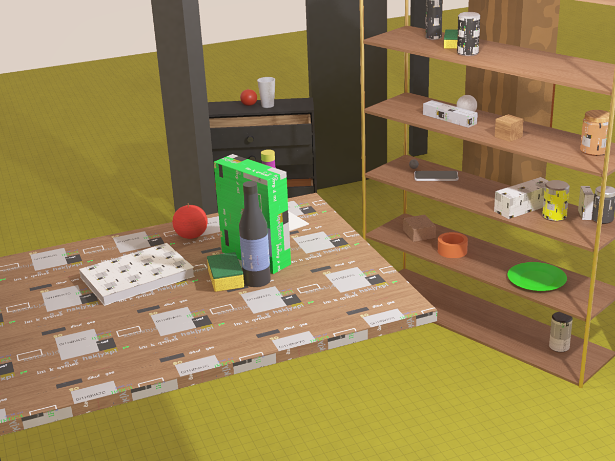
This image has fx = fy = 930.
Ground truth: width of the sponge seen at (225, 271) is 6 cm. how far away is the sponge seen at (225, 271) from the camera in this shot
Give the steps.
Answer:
Real size ≈ 6.0 cm (as stated)
Opposite edges: (209, 274), (241, 269)
Apparent size = √((241 − 209)² + (274 − 269)²) = 32 px
Distance = focal length × real size / apparent size = 930 × 6.0 / 32 = 174.4 cm
